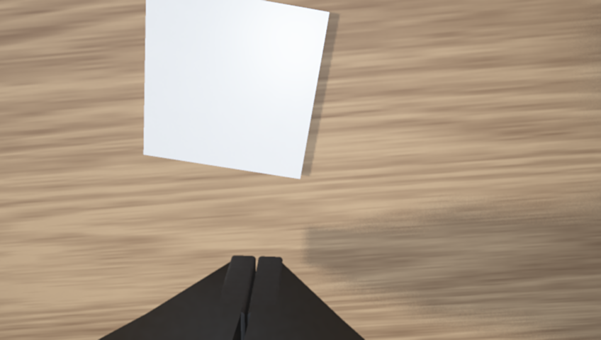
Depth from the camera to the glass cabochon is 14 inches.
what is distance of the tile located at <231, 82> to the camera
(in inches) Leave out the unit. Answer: 4.2
